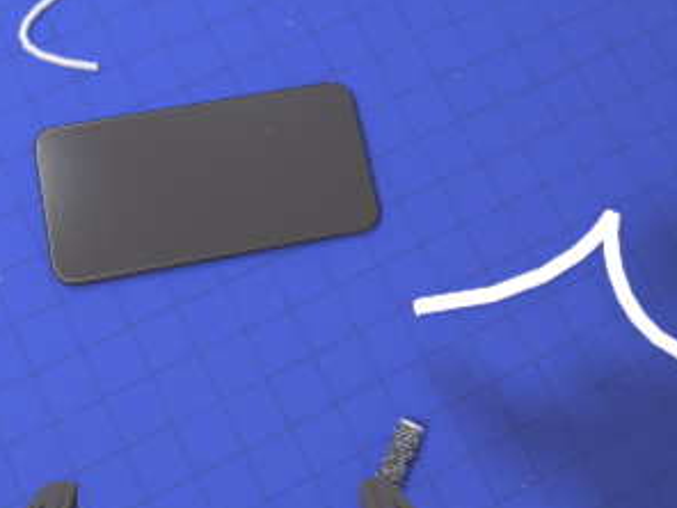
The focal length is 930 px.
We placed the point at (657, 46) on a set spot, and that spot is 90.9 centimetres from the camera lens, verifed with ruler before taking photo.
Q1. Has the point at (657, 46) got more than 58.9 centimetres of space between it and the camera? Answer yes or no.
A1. Yes

